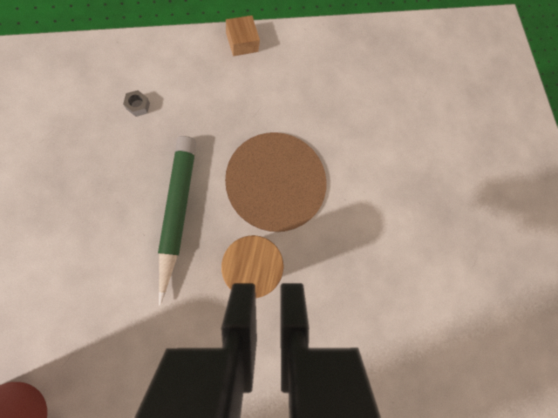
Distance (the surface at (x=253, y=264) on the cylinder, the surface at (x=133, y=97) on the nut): 20.4cm
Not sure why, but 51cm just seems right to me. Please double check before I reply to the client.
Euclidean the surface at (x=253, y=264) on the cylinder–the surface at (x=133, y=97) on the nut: 20.4cm
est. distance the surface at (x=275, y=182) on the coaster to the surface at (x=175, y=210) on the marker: 9.5cm
